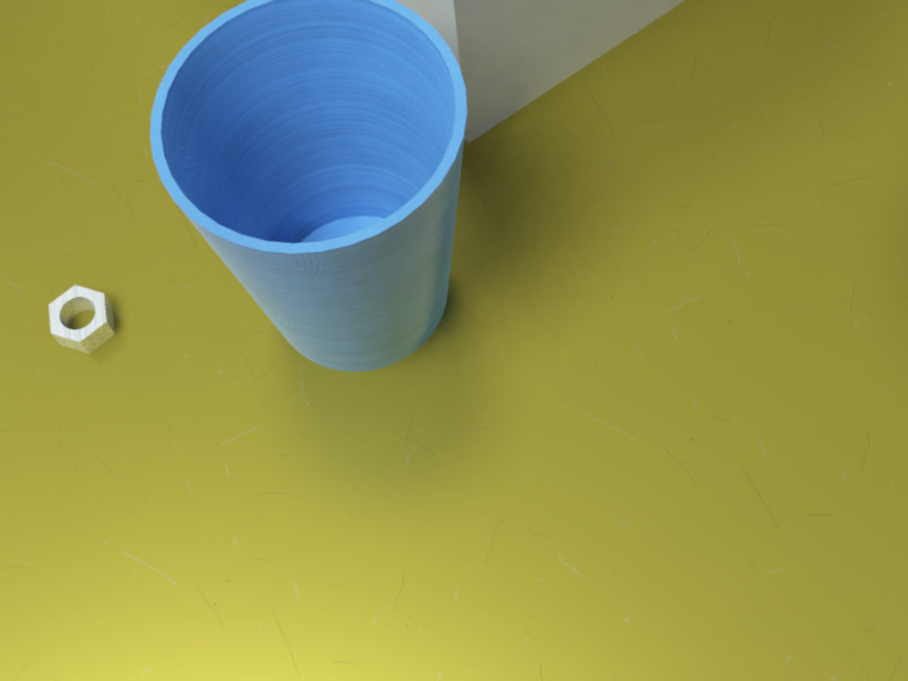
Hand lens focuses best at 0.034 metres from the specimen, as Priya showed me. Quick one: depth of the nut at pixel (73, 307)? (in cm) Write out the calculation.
Physical size: about 2.2 cm
Endpoints: (56, 338), (108, 299)
Size in the image = sqrt((108 - 56)^2 + (338 - 299)^2) = 65 px
Focal length: about 1320 px
Distance = focal length * physical size / size in the image = 1320 * 2.2 / 65 = 44.7 cm
